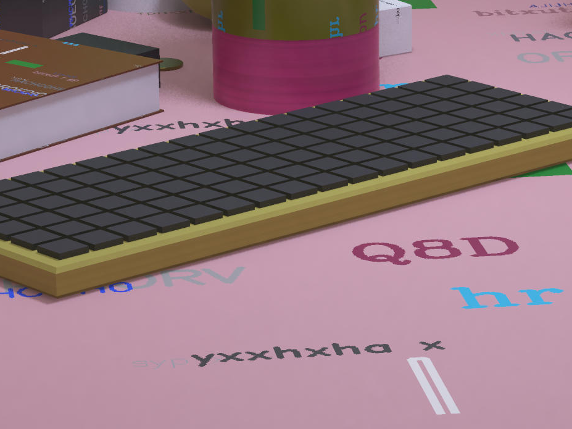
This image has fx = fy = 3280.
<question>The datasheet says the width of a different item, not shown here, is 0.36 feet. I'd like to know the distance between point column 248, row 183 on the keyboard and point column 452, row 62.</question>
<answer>1 foot</answer>
